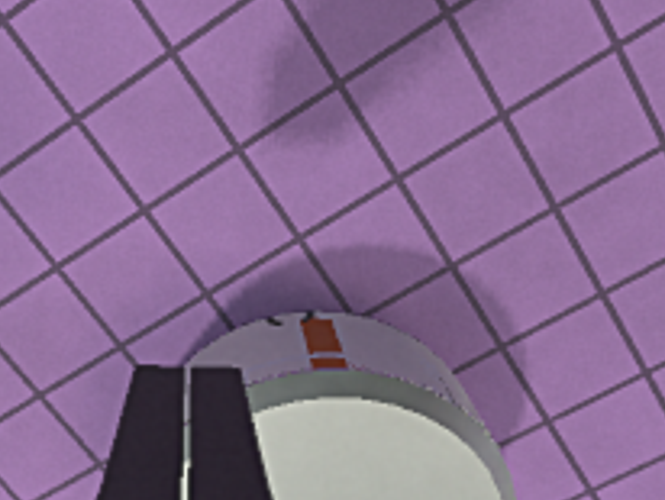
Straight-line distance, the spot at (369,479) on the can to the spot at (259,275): 5.2 centimetres.
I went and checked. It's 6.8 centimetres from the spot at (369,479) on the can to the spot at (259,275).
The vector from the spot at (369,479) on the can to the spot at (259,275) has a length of 6.8 centimetres.
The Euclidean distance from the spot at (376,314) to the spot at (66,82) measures 12.3 centimetres.
